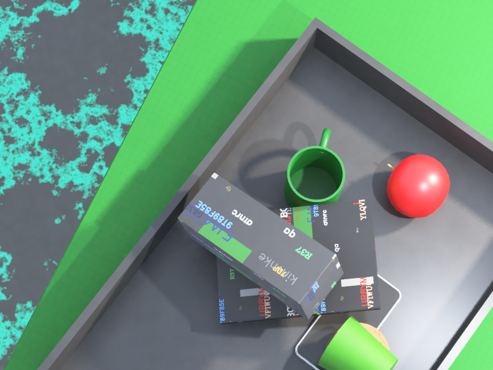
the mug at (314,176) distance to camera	1.69 meters
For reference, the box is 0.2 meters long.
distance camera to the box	1.52 meters
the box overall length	0.2 meters
